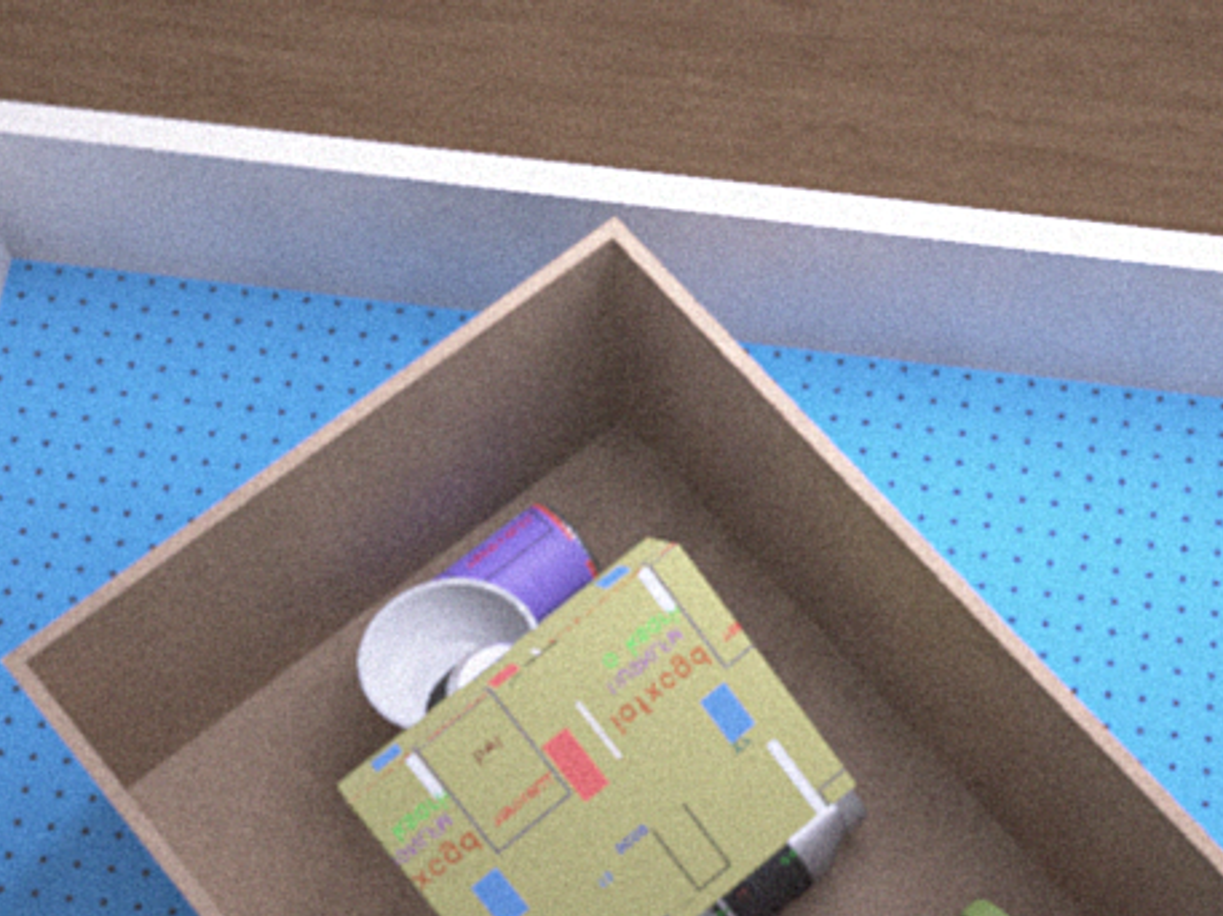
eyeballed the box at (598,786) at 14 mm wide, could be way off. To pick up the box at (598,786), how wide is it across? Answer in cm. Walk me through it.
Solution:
Distance from the camera ~ 110.6 cm
Edges: (440, 914), (758, 659)
Apparent size = sqrt((758 - 440)**2 + (914 - 659)**2) = 408 px
Focal length ~ 2230 px
True size = distance from the camera * apparent size / focal length = 110.6 * 408 / 2230 = 20.2 cm
